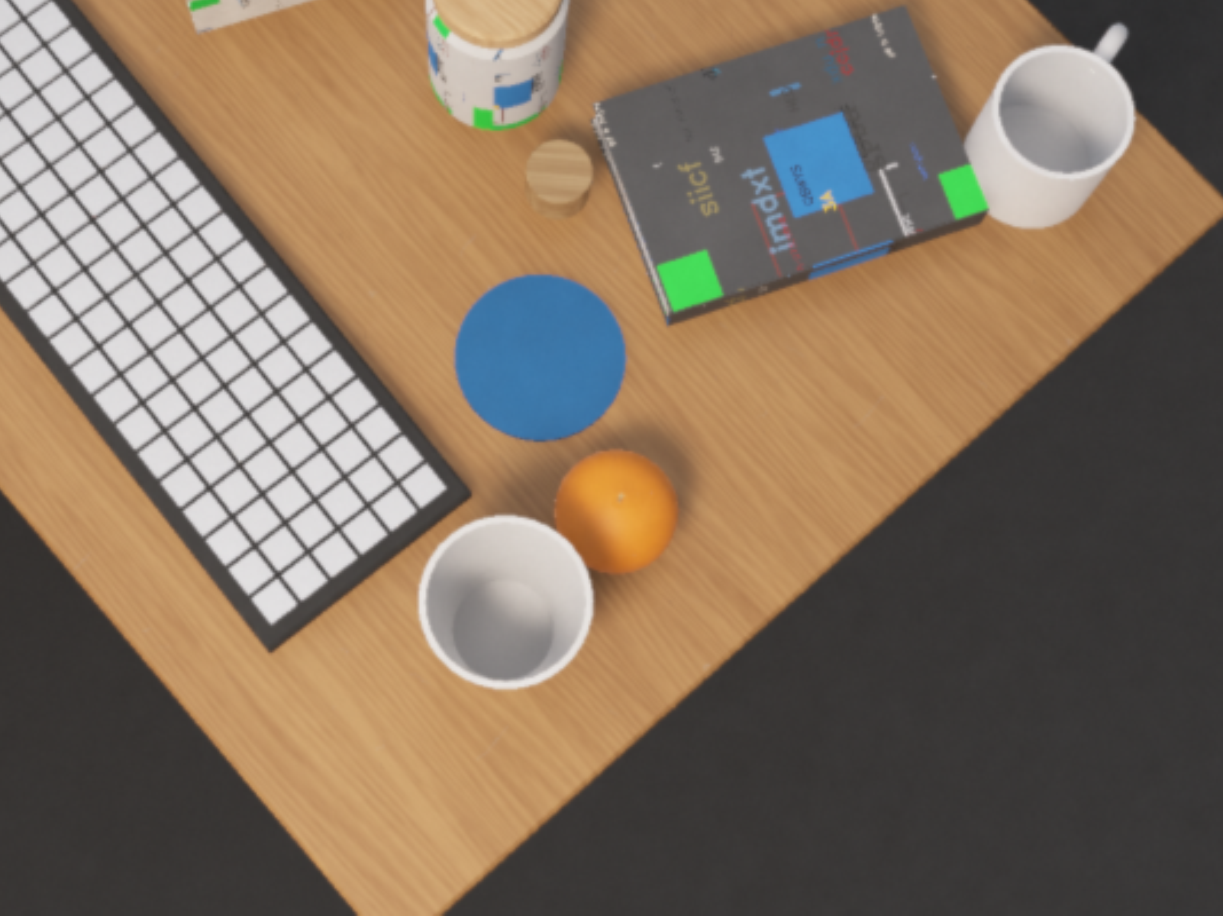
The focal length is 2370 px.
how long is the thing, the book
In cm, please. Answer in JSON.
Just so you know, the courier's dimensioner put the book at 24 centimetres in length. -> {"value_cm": 24}
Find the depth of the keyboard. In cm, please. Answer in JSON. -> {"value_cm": 163.7}
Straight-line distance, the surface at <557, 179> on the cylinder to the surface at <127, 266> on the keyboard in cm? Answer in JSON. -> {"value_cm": 30.4}
